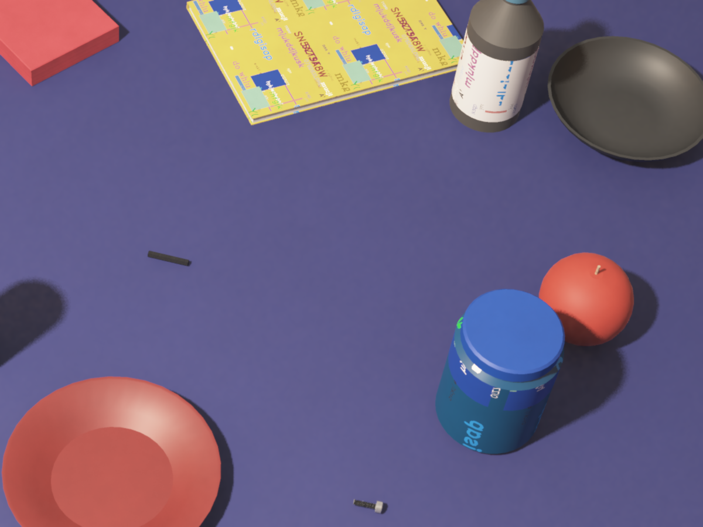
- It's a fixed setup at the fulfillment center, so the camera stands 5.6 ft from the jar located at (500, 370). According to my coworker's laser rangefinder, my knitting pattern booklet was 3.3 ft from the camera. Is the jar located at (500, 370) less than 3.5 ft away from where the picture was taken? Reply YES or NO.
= NO.
